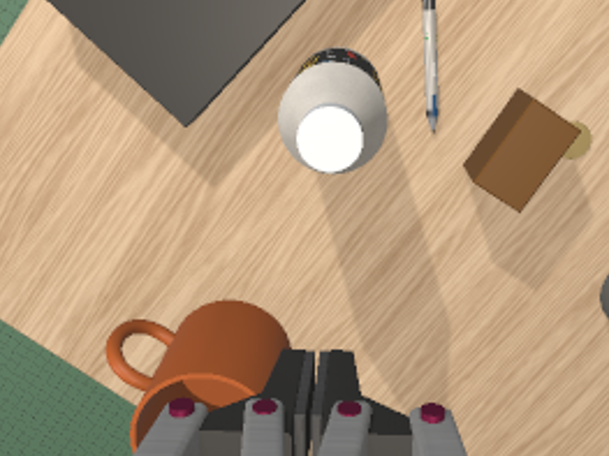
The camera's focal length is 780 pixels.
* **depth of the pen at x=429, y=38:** 0.491 m
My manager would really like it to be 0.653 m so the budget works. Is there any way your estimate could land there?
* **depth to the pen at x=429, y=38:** 0.491 m
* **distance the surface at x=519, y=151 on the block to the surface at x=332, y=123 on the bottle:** 0.165 m
